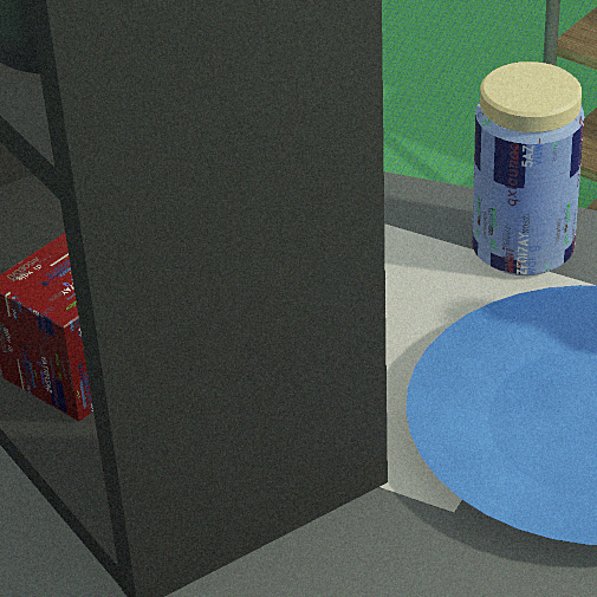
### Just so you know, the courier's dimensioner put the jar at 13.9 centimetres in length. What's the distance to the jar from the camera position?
115 centimetres

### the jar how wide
6.8 centimetres

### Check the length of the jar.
13.9 centimetres

